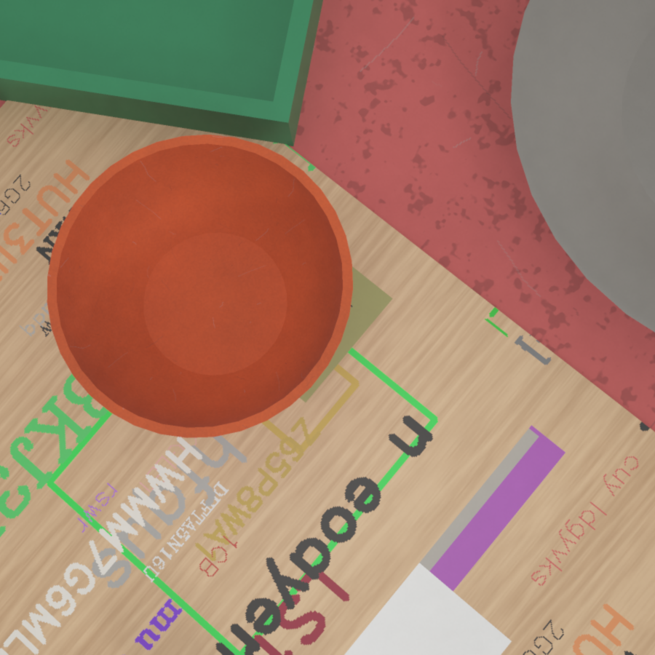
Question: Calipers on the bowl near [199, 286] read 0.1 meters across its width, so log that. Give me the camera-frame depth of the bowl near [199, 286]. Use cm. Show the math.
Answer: Physical span ≈ 10.0 cm (given)
Opposite edges: (47, 286), (352, 286)
Span in the image = 352 - 47 = 305 px
Focal length ≈ 980 px
Depth = focal length * physical span / span in the image = 980 * 10.0 / 305 = 32.1 cm
